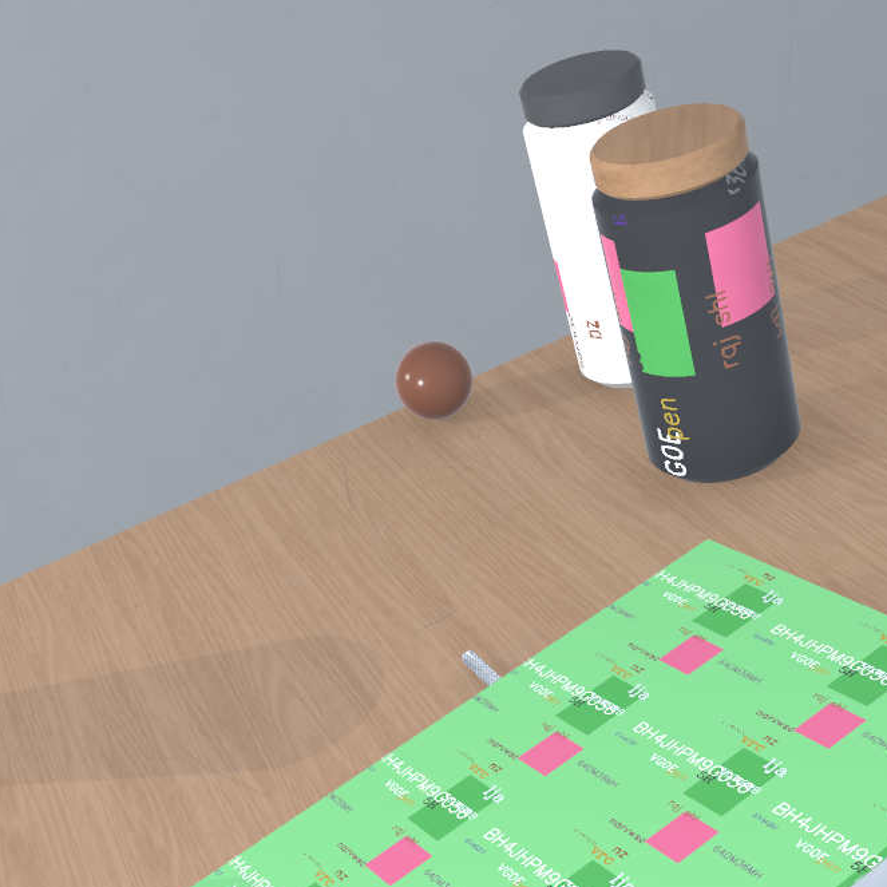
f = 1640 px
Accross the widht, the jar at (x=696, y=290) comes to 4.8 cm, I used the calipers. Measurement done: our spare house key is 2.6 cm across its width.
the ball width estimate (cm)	2.8
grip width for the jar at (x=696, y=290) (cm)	4.8
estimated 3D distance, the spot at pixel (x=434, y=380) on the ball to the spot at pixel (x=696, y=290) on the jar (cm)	13.3
